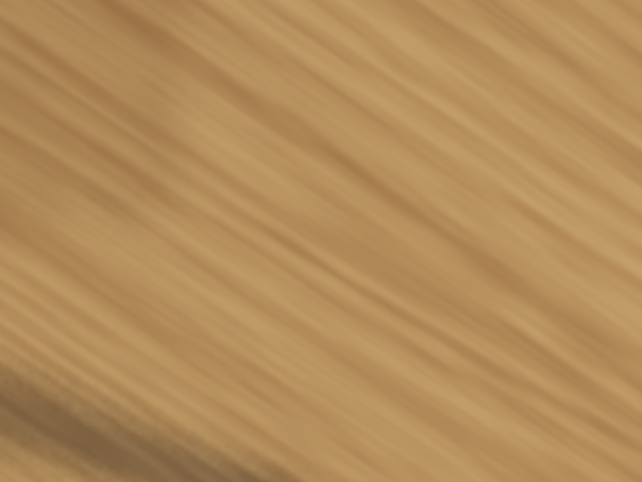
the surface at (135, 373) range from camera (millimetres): 233
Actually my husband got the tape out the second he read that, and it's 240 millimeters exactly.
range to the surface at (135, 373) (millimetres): 240
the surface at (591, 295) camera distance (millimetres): 221
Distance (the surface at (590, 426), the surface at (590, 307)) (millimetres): 22
